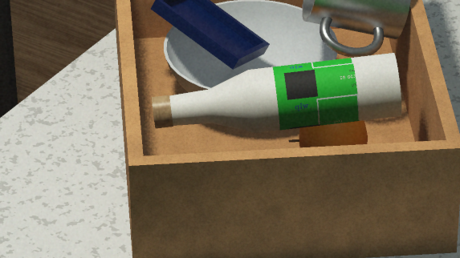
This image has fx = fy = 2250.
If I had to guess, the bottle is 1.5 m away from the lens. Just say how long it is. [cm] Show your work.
Depth ≈ 209.9 cm
Edges: (153, 112), (399, 84)
Apparent size = √((399 - 153)² + (112 - 84)²) = 248 px
Actual size = depth × apparent size / focal length = 209.9 × 248 / 2250 = 23.1 cm
